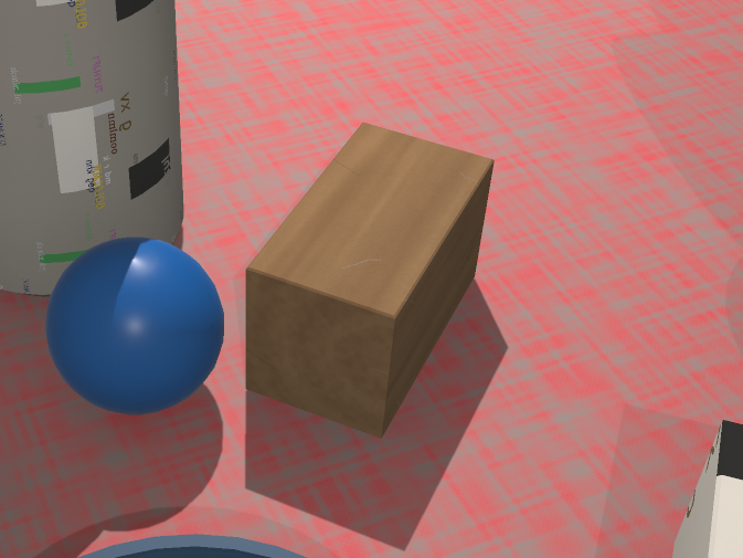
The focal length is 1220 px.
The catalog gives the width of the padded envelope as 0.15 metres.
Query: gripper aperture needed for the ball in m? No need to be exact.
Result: 0.04
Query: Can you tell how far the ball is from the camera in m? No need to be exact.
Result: 0.27
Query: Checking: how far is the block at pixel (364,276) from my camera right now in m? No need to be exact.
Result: 0.28
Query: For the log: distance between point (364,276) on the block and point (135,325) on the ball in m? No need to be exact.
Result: 0.05
